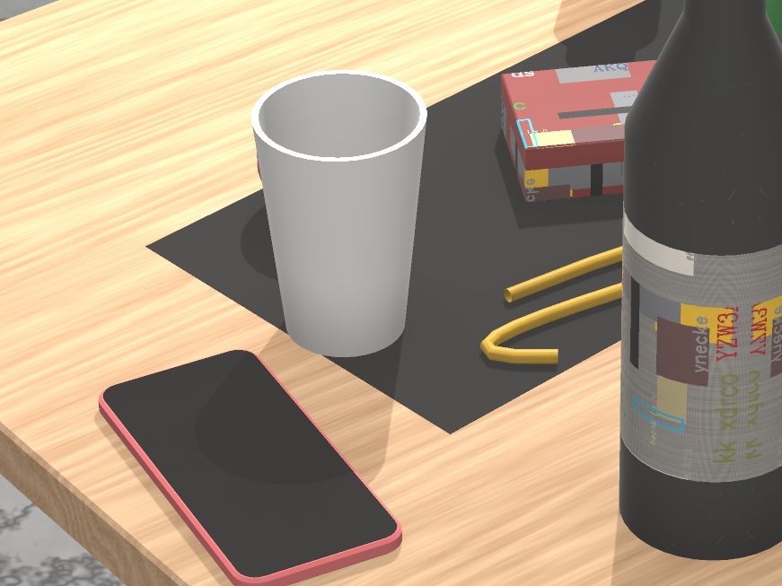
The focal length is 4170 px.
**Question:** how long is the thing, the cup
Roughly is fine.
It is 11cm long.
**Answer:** 11cm.

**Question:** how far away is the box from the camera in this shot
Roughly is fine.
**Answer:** 171cm.

